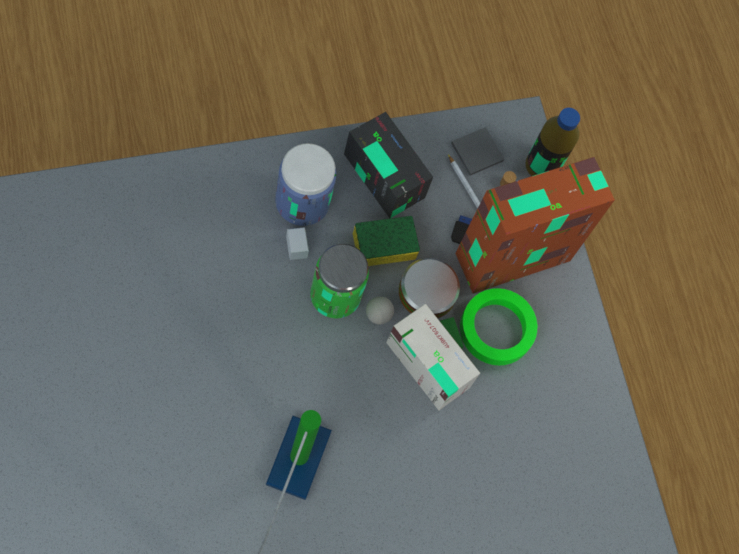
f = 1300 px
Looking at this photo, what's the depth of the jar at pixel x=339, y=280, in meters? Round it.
1.8
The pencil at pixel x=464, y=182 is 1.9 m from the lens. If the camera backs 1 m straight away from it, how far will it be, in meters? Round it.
2.9
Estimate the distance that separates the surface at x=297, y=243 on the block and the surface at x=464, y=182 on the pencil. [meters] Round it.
0.3
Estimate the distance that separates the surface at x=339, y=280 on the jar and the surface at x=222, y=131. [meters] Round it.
1
